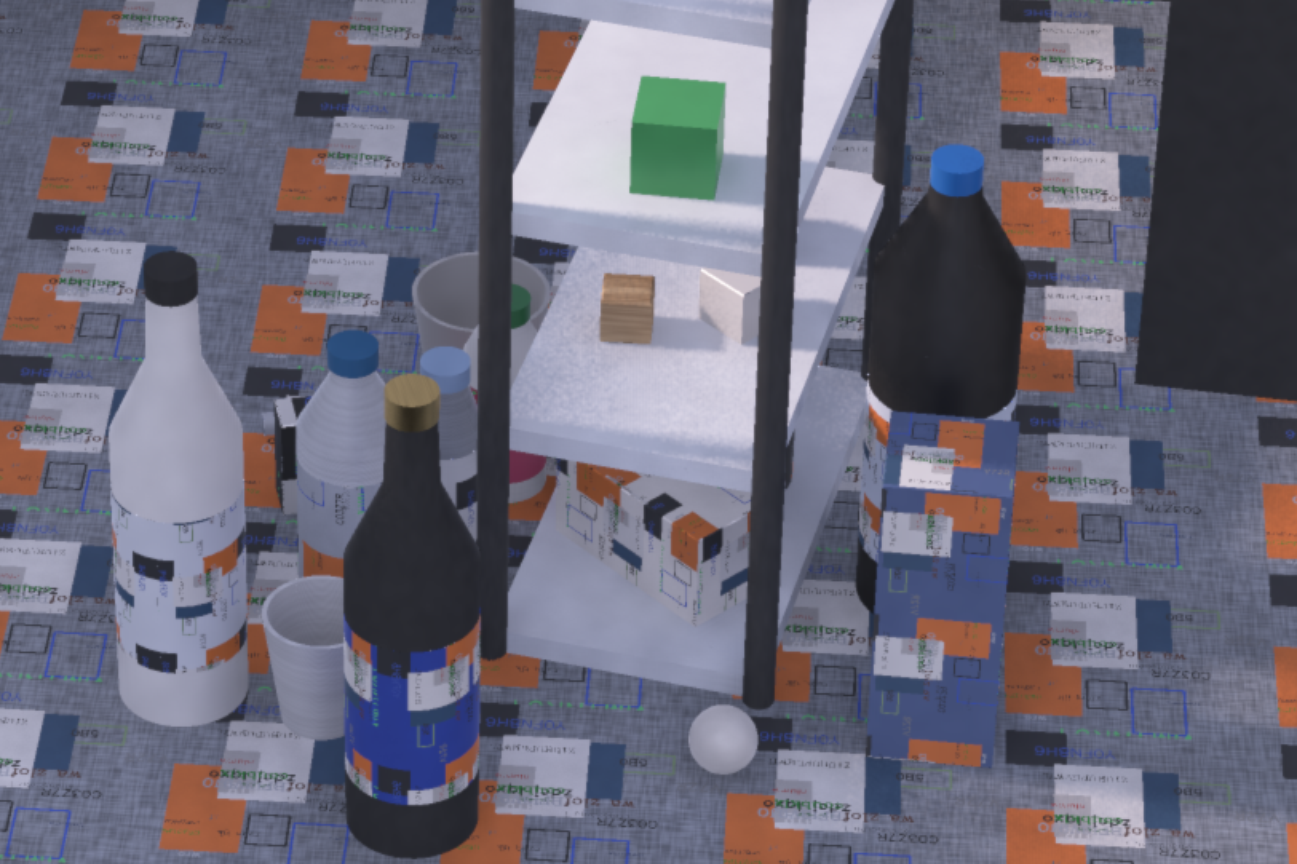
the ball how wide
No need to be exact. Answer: 4 centimetres or so.
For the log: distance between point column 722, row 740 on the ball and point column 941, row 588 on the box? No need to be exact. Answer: Somewhere around 16 centimetres.
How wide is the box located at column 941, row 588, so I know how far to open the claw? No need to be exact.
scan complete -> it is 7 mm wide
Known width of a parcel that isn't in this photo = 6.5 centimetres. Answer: Roughly 7 centimetres. The 7 mm figure must have the wrong number or unit.
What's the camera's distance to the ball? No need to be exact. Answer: 312 centimetres.
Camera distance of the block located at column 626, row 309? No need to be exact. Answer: Around 319 centimetres.
